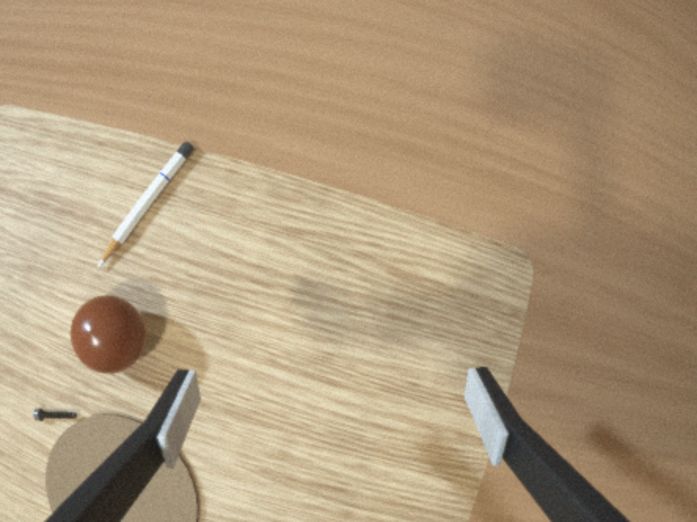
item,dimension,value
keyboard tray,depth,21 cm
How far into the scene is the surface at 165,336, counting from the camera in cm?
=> 23 cm
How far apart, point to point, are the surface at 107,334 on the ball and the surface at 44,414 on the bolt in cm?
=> 7.9 cm
